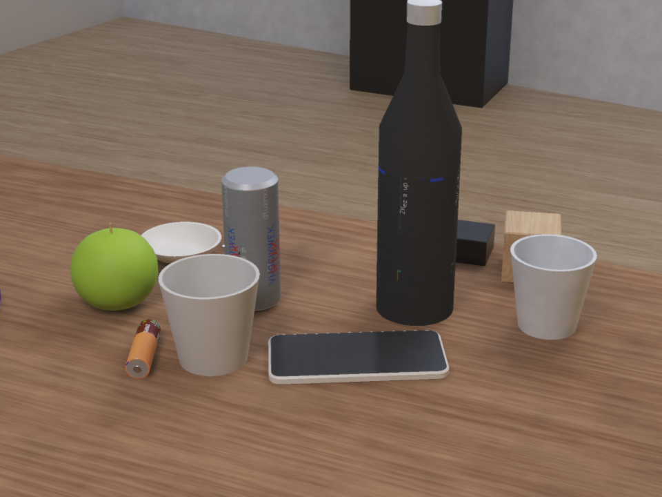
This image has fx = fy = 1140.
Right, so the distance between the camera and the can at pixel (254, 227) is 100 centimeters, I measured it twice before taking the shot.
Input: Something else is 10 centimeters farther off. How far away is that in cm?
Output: 110 centimeters
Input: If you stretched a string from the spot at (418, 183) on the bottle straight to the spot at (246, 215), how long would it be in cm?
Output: around 15.4 centimeters
